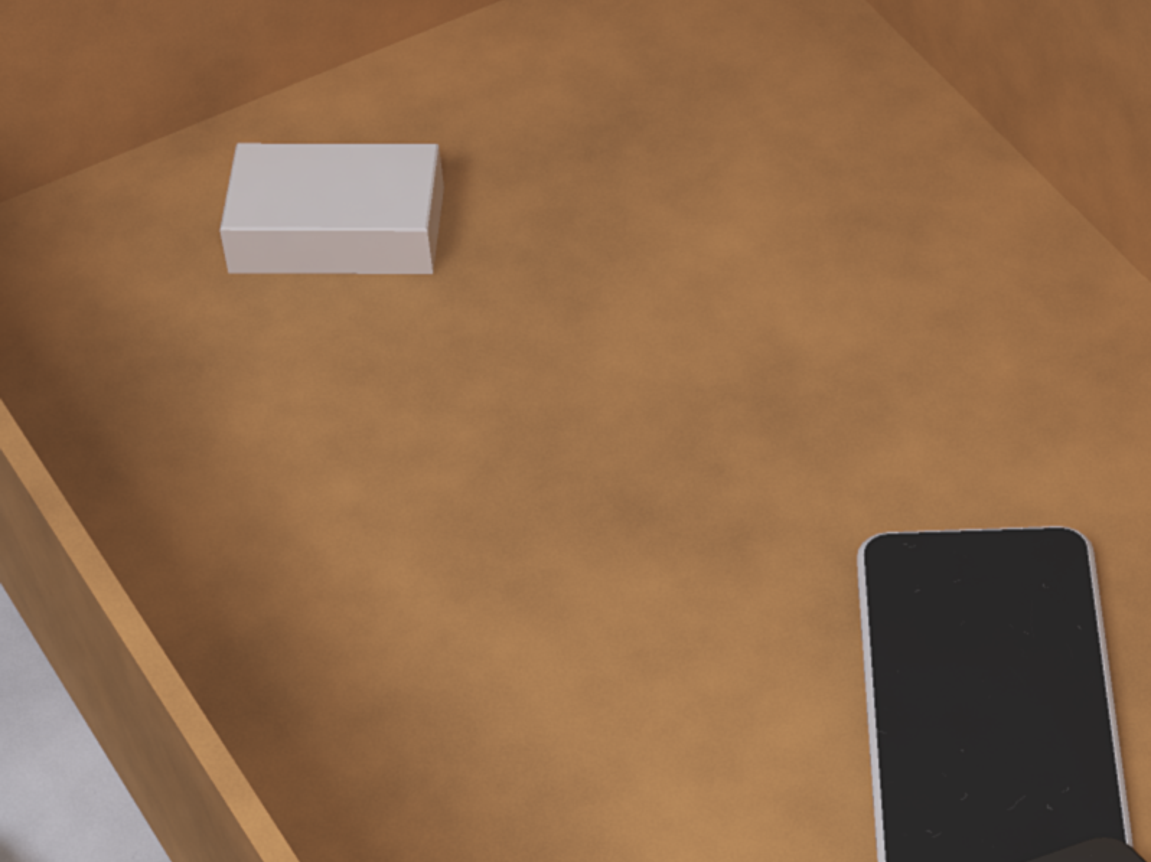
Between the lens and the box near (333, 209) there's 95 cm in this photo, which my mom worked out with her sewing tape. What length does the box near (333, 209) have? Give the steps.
Distance ≈ 95.0 cm, as given
Edge pixels: (224, 209), (440, 209)
Size in pixels = 440 − 224 = 216 px
Focal length ≈ 3180 px
Physical size = distance × size in pixels / focal length = 95.0 × 216 / 3180 = 6.5 cm
